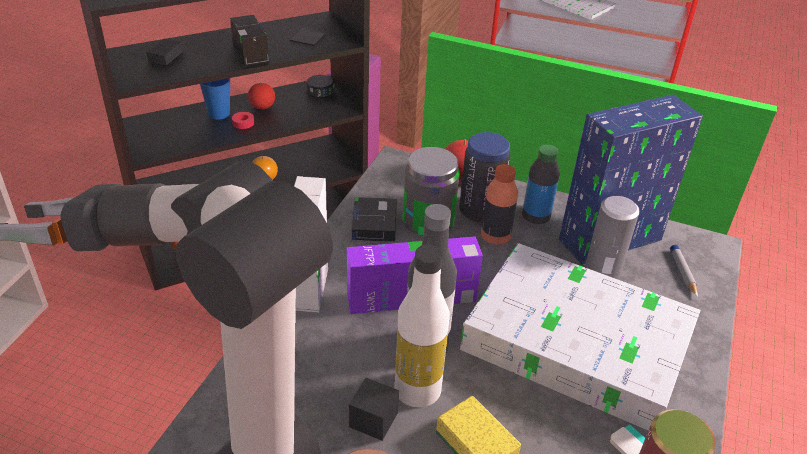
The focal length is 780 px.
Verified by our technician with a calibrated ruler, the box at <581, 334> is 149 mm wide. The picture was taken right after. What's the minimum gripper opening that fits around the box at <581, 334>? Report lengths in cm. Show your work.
Physical size ≈ 14.9 cm (given)
Answer: 14.9 cm
